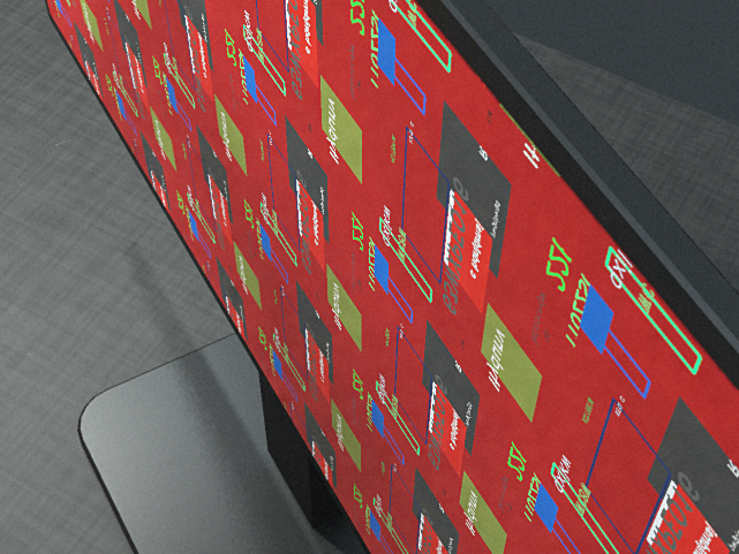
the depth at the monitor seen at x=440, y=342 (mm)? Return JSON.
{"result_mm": 360}
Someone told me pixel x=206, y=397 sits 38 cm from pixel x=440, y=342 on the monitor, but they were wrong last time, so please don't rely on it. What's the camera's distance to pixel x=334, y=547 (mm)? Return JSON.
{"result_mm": 703}
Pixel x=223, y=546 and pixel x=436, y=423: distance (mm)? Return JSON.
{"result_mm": 340}
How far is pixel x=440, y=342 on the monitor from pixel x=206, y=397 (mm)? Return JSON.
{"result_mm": 417}
